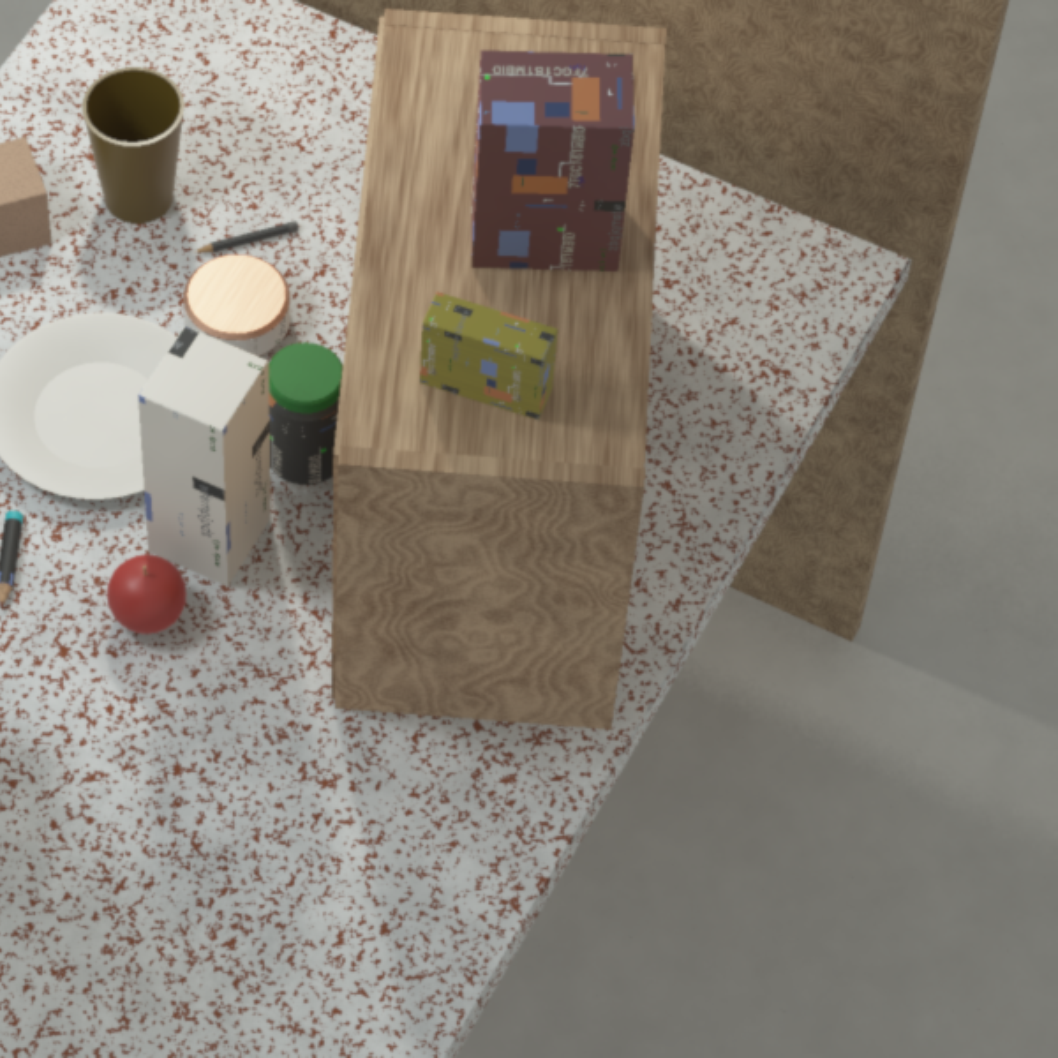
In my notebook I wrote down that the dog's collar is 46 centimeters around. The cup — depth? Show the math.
Actual size ≈ 12.8 cm
Edge pixels: (133, 67), (133, 223)
Size in pixels = 223 - 67 = 156 px
Focal length ≈ 3680 px
Distance from the camera = focal length * actual size / size in pixels = 3680 * 12.8 / 156 = 301.9 cm
